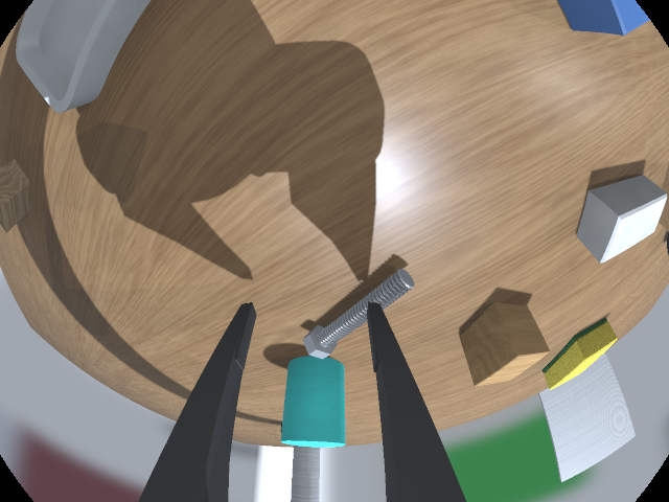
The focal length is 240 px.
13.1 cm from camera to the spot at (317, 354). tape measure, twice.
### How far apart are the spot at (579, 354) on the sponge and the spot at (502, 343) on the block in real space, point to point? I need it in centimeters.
I get 23.9 cm.

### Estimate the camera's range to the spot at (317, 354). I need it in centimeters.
13.1 cm from the camera.

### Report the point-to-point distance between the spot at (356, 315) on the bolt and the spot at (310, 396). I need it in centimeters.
Straight line: 7.7 cm.

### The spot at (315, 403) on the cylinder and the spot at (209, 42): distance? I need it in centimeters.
It comes to 19.1 cm.

